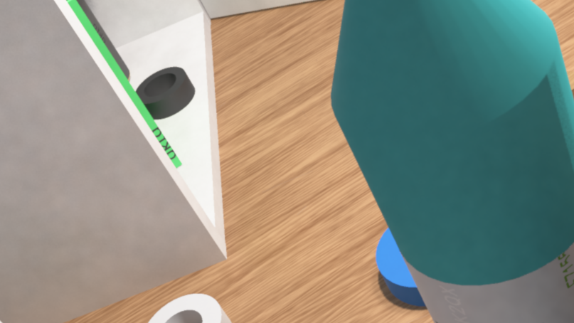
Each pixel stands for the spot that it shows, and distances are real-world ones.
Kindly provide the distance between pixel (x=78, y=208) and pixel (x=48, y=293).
84 millimeters
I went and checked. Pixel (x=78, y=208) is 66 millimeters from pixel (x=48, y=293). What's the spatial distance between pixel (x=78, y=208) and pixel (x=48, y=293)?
66 millimeters
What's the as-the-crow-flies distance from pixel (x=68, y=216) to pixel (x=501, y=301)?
283 millimeters
